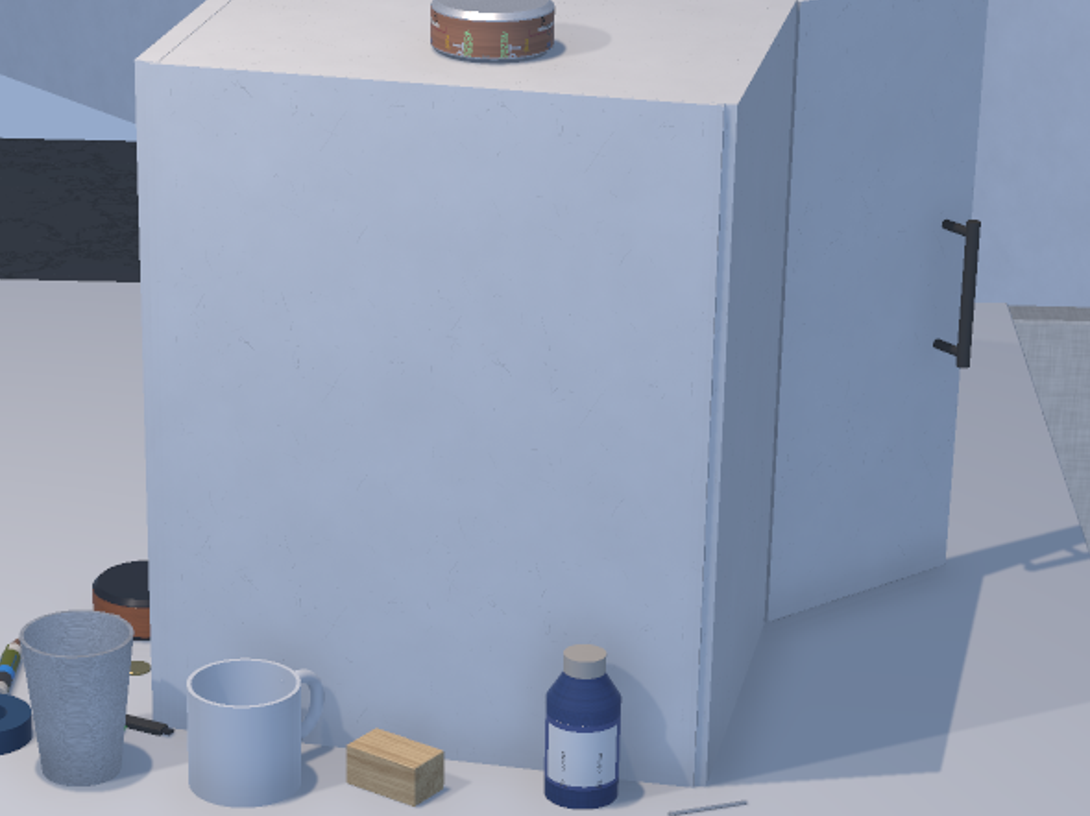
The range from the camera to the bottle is 7.8 ft.
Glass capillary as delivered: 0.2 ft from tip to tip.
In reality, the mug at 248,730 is 0.3 ft wide.
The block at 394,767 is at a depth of 7.8 ft.
